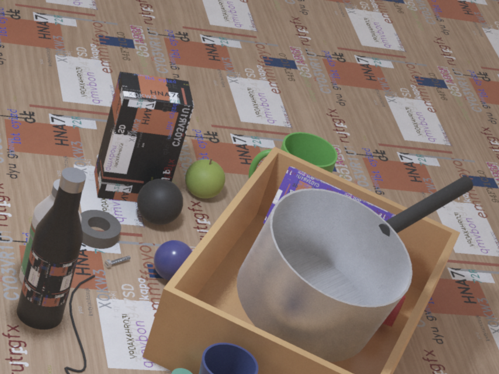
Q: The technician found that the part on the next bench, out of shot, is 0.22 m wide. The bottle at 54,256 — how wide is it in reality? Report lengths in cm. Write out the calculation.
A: Distance ≈ 184.4 cm
Endpoints: (32, 242), (78, 254)
Apparent size = √((78 − 32)² + (254 − 242)²) = 48 px
Focal length ≈ 1480 px
Actual size = distance × apparent size / focal length = 184.4 × 48 / 1480 = 6.0 cm
